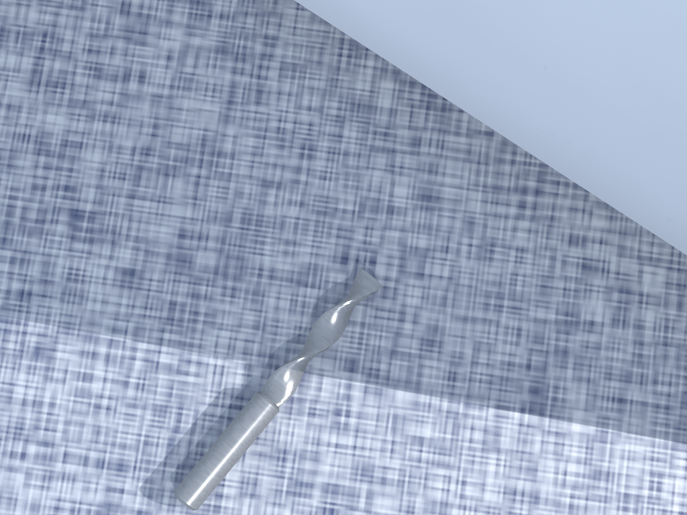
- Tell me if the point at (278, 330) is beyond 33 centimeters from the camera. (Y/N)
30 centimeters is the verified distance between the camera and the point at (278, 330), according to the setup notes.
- N
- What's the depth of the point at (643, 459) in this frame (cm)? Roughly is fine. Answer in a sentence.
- Measured from the camera, the point at (643, 459) is 30 centimeters away.
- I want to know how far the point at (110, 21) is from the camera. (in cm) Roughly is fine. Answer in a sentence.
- The z-distance from the camera to the point at (110, 21) is 31 centimeters.
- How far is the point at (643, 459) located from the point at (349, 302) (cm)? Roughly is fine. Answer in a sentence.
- The distance from the point at (643, 459) to the point at (349, 302) is 9 centimeters.
